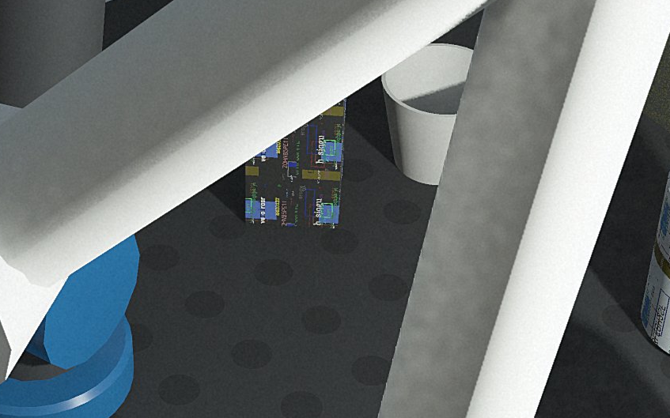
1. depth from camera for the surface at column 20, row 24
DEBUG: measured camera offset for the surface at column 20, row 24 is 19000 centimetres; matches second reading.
I think there's been a mix-up: it looks like 98 centimetres, not 19000 centimetres.
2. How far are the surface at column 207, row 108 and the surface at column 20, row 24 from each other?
roughly 46.2 centimetres
